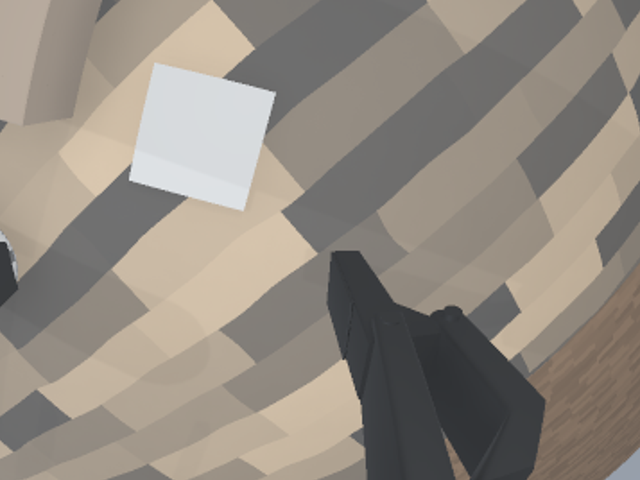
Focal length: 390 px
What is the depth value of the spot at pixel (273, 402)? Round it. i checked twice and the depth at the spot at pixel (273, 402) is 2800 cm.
Roughly 28 cm. The 2800 cm figure must have the wrong number or unit.
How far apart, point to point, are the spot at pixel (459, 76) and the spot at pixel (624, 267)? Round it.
about 25 cm
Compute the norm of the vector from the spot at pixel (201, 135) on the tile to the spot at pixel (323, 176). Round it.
about 7 cm
